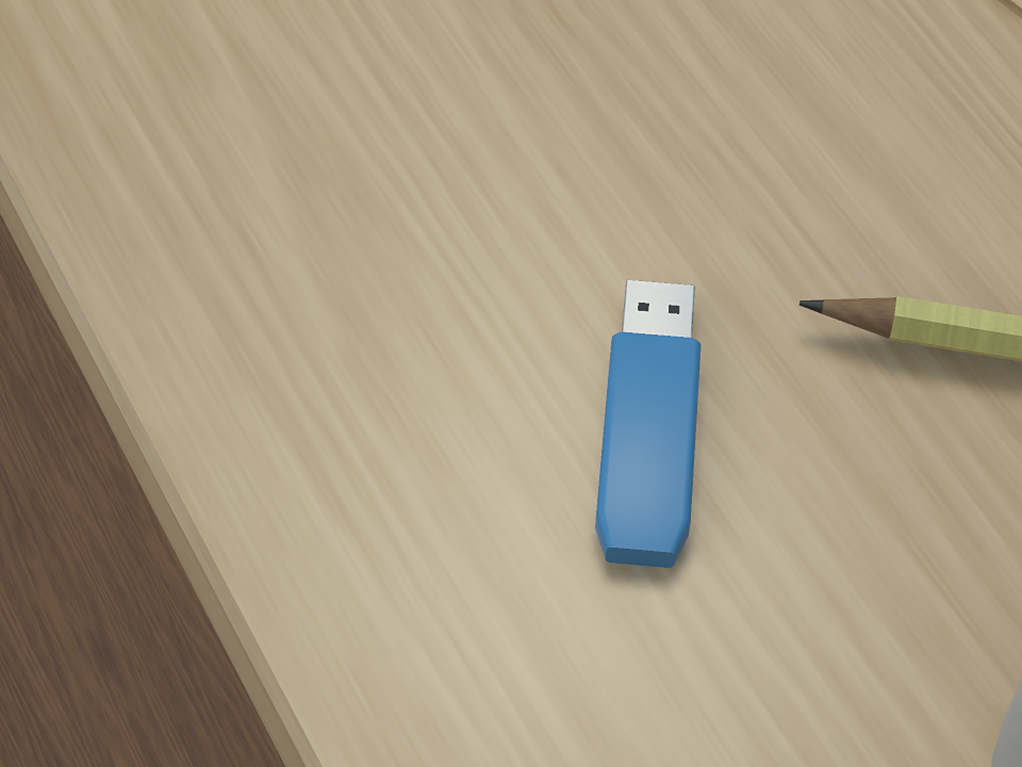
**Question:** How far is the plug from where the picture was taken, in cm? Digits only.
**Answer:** 35.8

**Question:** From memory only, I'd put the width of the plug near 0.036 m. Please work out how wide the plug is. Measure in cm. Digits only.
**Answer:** 1.5

